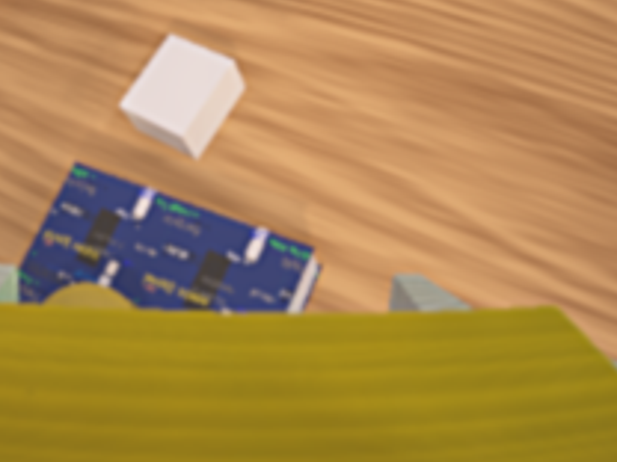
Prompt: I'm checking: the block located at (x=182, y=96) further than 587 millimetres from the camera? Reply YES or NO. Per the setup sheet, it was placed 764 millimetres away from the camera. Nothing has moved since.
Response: YES

